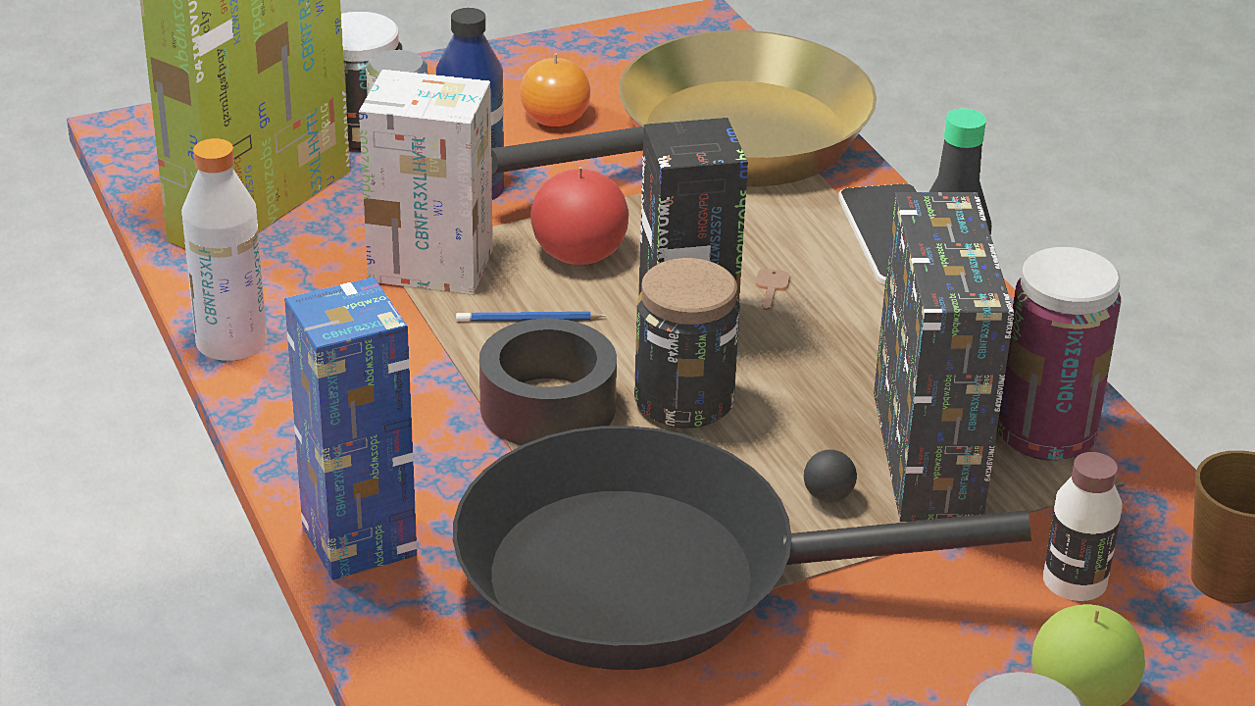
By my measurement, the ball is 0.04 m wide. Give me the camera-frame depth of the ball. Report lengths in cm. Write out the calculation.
True span = 4.0 cm (as stated)
Edge pixels: (804, 476), (856, 476)
Apparent span = 856 - 804 = 52 px
Focal length: about 2310 px
Distance = focal length * true span / apparent span = 2310 * 4.0 / 52 = 177.7 cm
